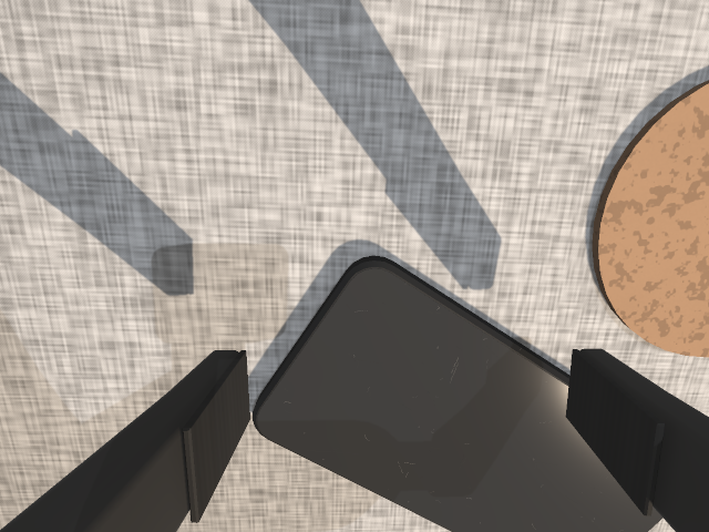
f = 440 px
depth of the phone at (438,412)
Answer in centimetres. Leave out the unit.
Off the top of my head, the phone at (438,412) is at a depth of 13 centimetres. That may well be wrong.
14.6
